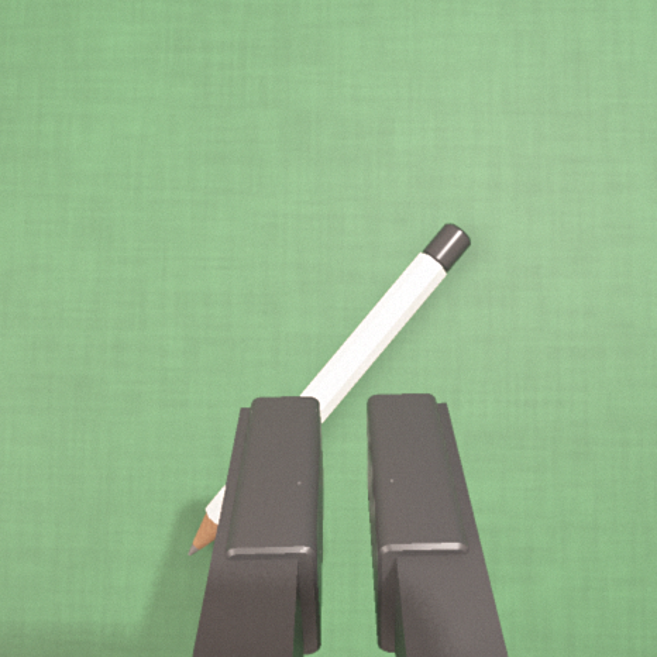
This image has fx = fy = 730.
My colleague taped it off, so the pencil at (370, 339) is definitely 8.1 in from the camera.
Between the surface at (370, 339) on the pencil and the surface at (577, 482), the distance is 2.9 in.
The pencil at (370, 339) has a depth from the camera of 8.1 in.
